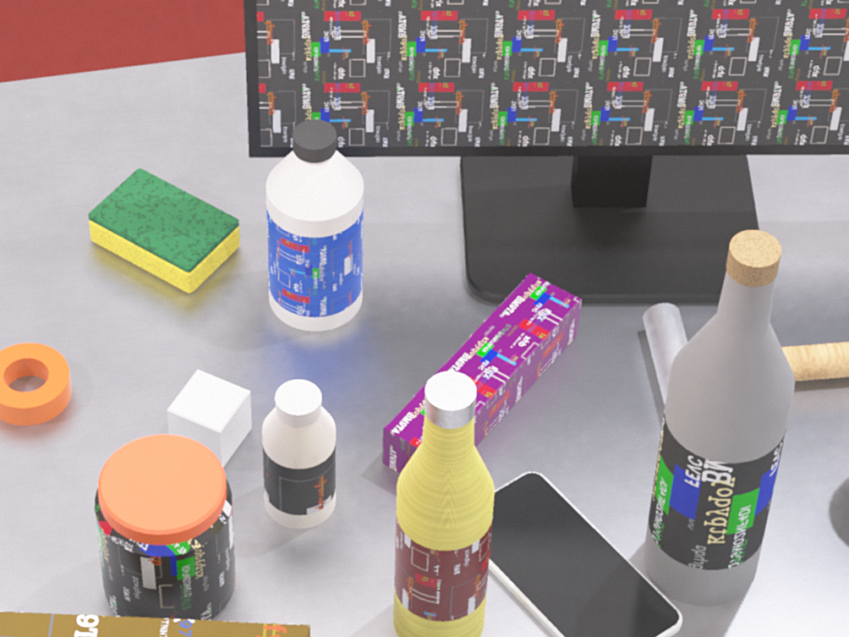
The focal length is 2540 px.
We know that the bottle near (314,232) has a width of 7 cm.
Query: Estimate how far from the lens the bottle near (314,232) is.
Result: 184 cm
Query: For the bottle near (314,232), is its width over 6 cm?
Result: yes
